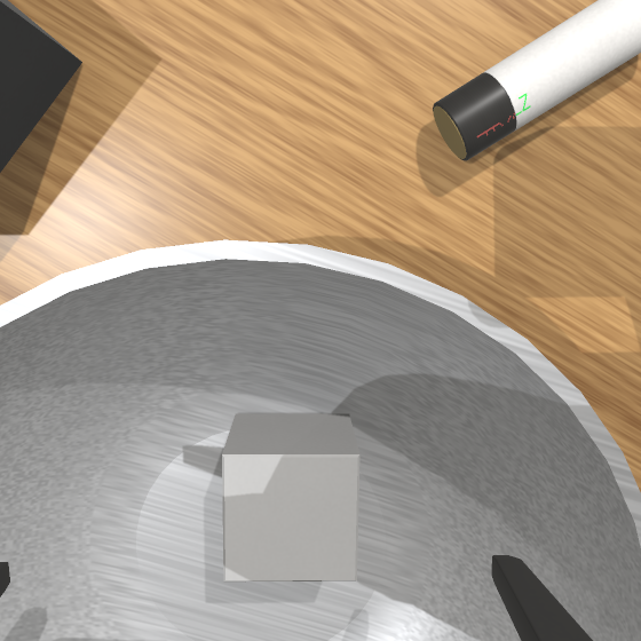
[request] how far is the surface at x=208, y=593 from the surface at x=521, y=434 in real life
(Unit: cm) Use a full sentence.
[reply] The vector from the surface at x=521, y=434 to the surface at x=208, y=593 has a length of 8.7 cm.
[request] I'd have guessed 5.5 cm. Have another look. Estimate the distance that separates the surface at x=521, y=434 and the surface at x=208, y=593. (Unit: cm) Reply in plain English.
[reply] Straight-line distance, the surface at x=521, y=434 to the surface at x=208, y=593: 8.7 cm.
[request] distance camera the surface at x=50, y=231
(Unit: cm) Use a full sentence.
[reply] The surface at x=50, y=231 is at a depth of 14.4 cm.
